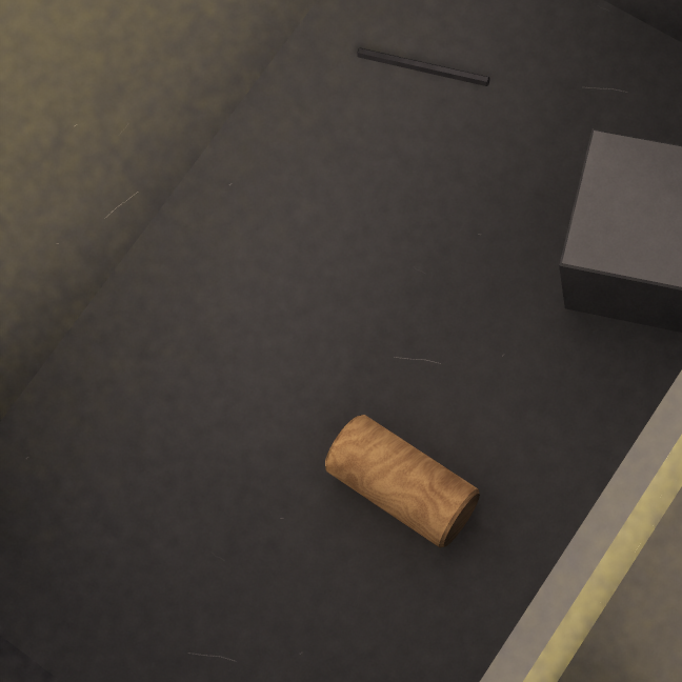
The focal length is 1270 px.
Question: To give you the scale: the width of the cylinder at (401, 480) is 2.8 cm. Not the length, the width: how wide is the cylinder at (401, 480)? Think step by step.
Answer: Actual size ≈ 2.8 cm (as stated)
No estimate is needed, so the answer is 2.8 cm.
